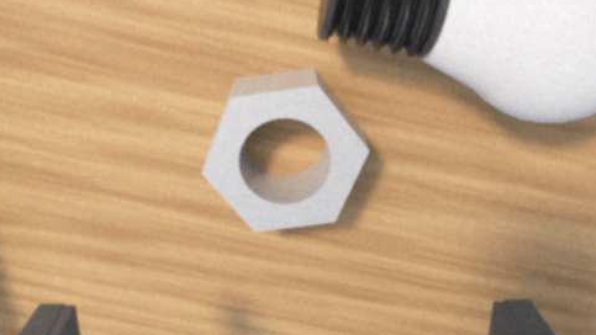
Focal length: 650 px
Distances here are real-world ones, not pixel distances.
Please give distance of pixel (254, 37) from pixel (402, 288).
About 0.093 metres apart.
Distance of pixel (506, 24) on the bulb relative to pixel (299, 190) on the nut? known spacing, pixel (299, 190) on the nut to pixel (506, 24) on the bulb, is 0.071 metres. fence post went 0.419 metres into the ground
I get 0.071 metres.
